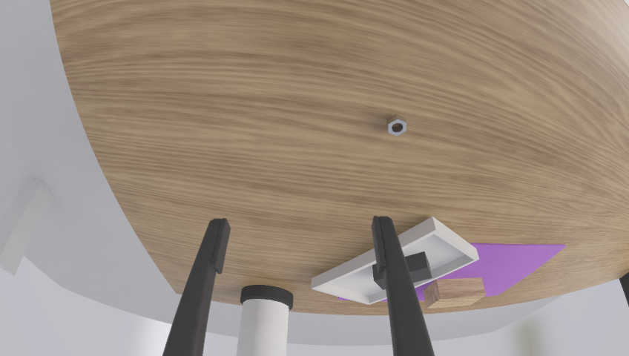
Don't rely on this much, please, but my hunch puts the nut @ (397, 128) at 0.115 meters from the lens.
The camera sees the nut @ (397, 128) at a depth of 0.192 meters.
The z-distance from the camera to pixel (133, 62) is 0.155 meters.
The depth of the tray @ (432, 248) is 0.314 meters.
